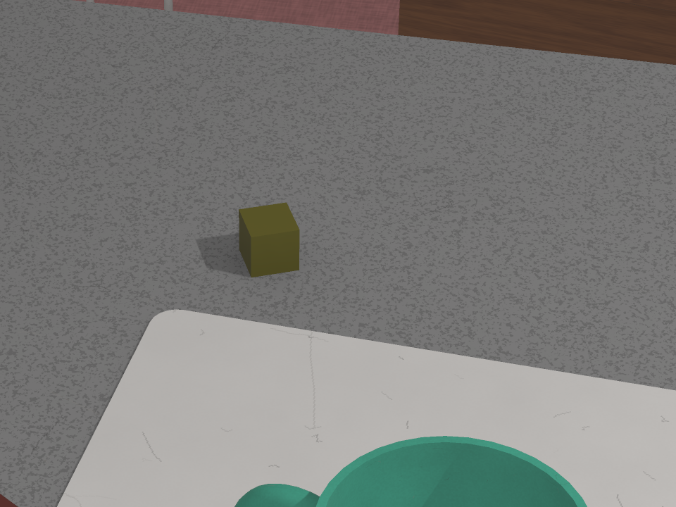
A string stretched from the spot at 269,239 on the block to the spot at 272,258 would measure 1 cm.
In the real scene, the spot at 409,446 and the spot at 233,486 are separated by 12.7 cm, point to point.
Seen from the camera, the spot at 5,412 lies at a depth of 76.5 cm.
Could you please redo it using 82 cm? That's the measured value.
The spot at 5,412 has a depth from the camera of 82 cm.
